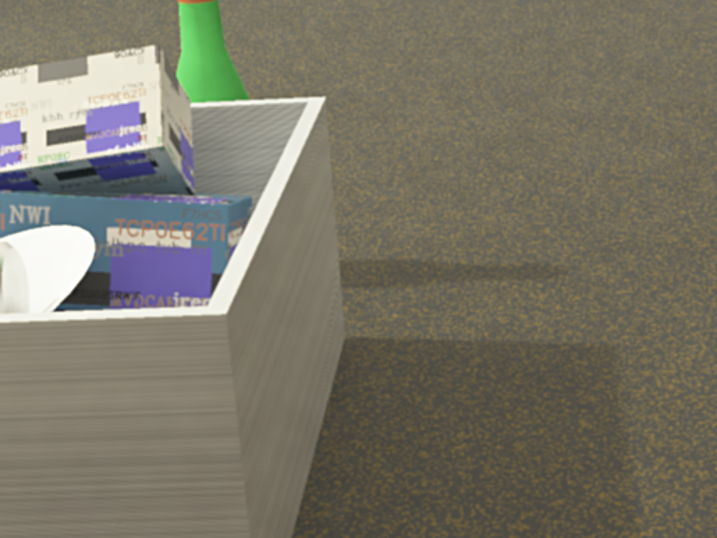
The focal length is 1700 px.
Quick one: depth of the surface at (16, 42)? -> 2287 mm
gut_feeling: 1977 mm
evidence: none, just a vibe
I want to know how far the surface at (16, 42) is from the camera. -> 2287 mm
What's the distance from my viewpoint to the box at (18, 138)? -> 1020 mm
